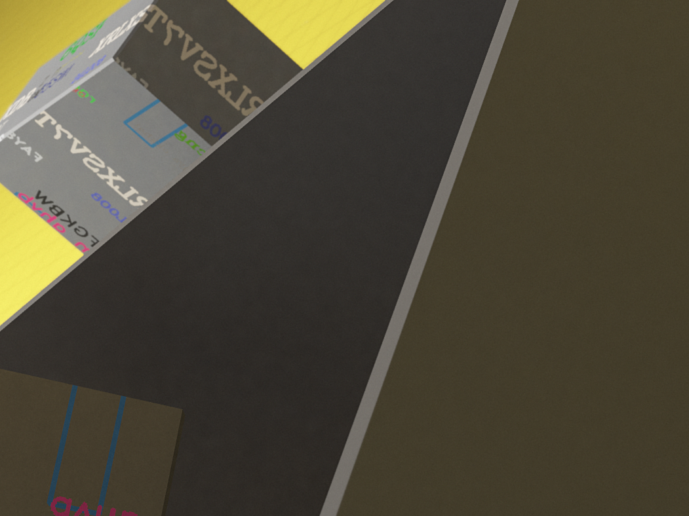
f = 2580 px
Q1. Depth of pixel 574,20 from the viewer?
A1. I'd estimate 0.414 m.

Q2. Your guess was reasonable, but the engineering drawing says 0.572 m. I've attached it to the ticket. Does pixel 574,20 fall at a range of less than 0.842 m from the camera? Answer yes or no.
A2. Yes

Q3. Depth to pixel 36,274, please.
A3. It's 2.059 m away.

